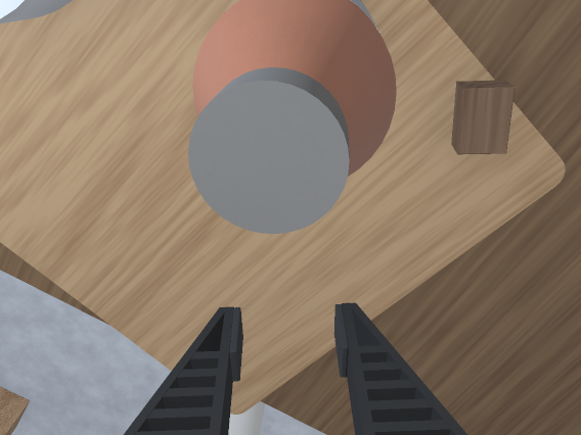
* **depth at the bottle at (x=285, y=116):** 9 centimetres
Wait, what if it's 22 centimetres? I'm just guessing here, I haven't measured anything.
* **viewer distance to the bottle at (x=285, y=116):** 9 centimetres
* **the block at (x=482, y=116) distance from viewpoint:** 25 centimetres
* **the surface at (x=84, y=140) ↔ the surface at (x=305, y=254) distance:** 14 centimetres
